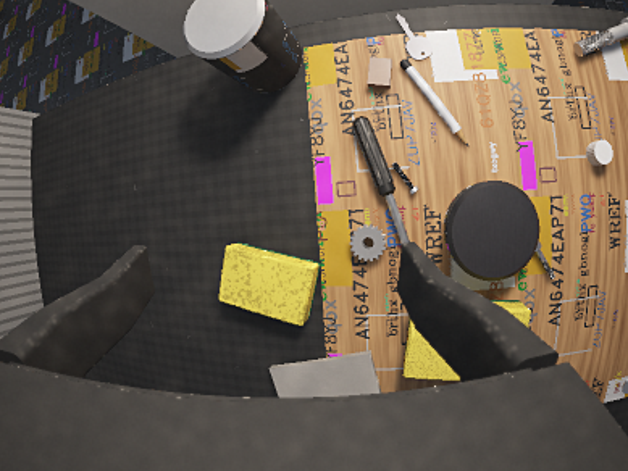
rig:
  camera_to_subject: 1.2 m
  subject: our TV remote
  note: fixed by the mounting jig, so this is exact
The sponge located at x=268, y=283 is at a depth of 0.327 m.
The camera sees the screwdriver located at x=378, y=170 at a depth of 0.304 m.
